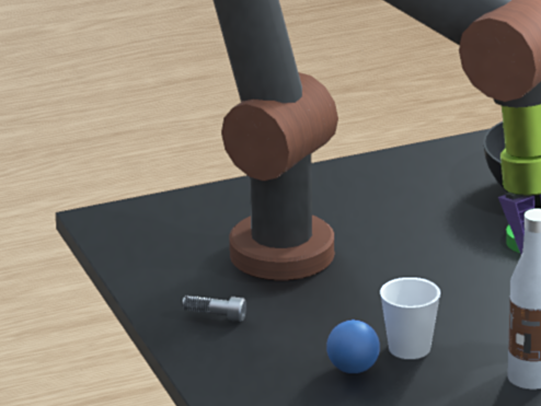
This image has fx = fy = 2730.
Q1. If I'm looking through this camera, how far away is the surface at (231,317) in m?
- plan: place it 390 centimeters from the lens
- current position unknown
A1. 3.55

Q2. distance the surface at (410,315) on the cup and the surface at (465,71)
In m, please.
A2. 0.32

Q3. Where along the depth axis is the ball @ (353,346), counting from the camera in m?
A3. 3.41

